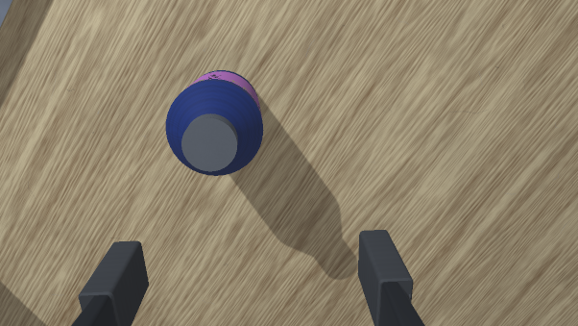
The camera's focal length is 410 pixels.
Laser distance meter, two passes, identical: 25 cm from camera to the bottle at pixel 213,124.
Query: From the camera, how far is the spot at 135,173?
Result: 40.3 cm.
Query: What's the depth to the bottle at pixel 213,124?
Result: 25 cm.
